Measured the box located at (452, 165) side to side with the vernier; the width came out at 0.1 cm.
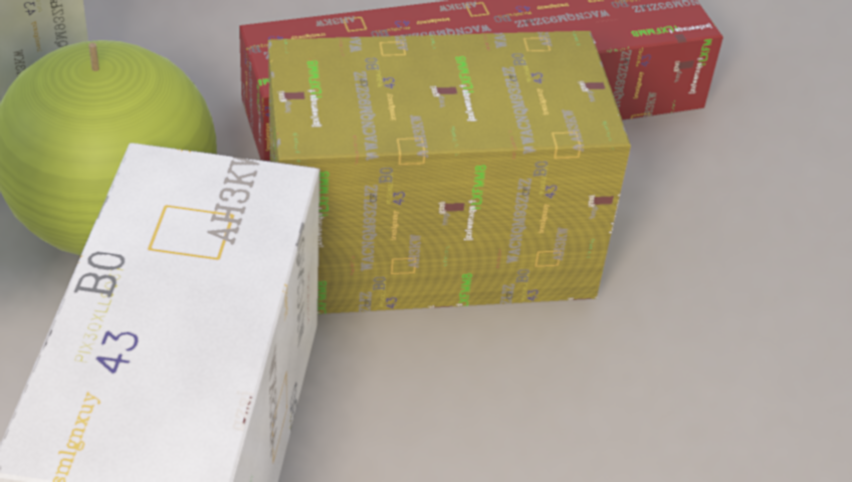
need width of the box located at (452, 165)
I think there's been a mix-up: it looks like 0.102m, not 0.1 cm.
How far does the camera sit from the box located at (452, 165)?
It's 0.455m away.
